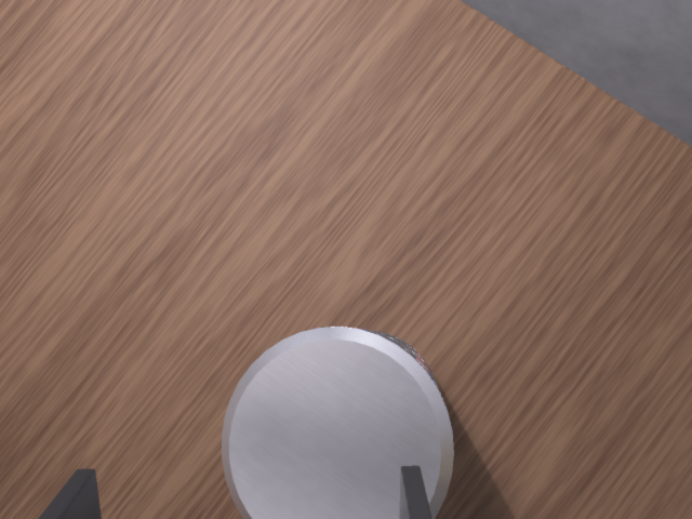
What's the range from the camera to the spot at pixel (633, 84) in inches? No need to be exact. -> 30 in
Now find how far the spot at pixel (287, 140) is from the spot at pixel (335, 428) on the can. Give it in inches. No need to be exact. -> 7 in
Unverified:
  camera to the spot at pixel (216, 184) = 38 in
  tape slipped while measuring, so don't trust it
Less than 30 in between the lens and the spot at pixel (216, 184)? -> yep
